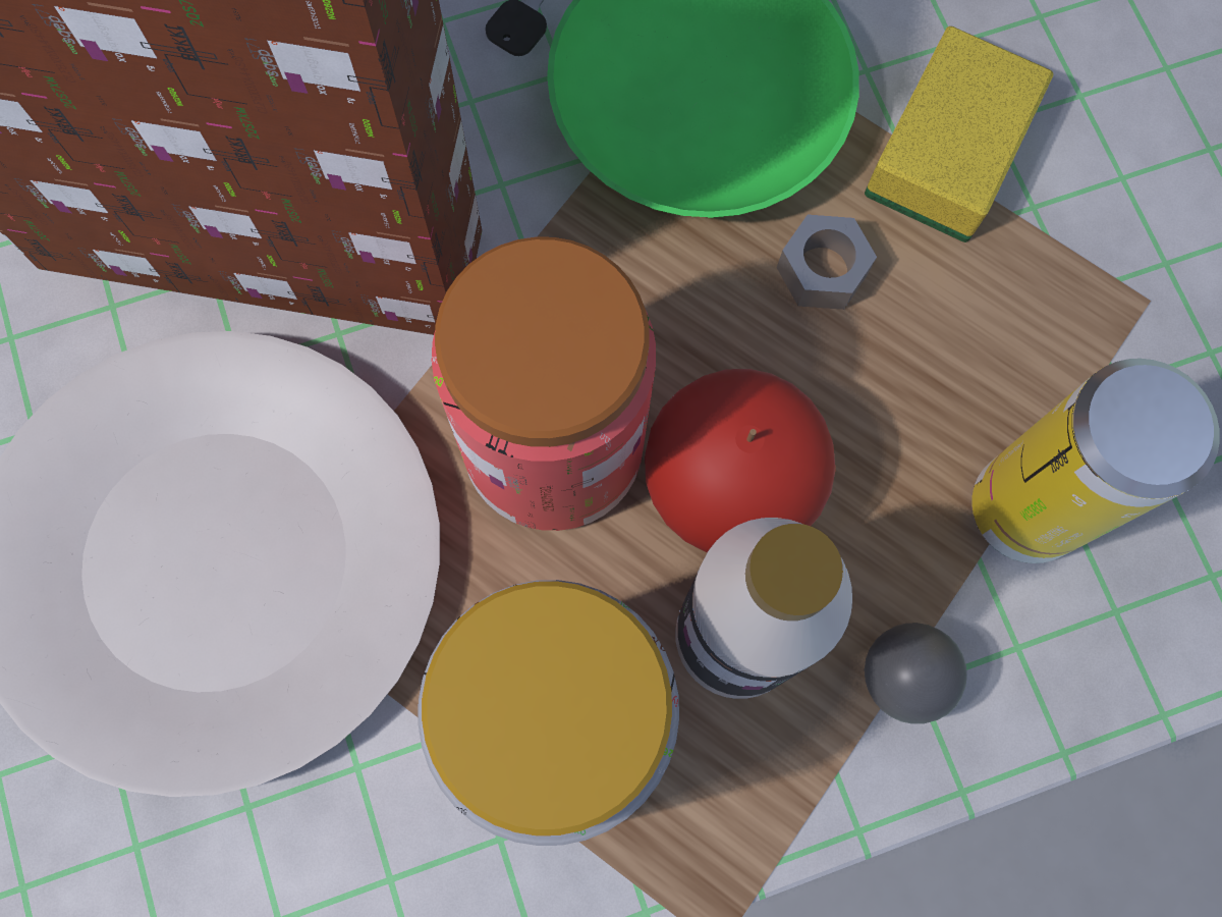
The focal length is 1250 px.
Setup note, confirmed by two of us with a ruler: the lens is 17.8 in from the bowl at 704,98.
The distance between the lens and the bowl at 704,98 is 17.8 in.
